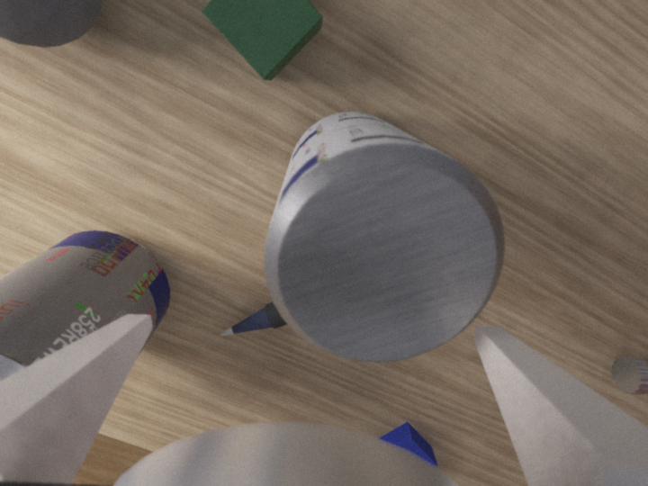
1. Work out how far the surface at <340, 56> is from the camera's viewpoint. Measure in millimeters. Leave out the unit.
192
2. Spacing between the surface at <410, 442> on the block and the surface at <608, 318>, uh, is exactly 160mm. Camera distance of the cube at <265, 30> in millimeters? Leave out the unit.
159
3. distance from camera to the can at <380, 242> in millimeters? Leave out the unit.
100
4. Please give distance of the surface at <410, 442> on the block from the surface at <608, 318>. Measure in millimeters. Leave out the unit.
160
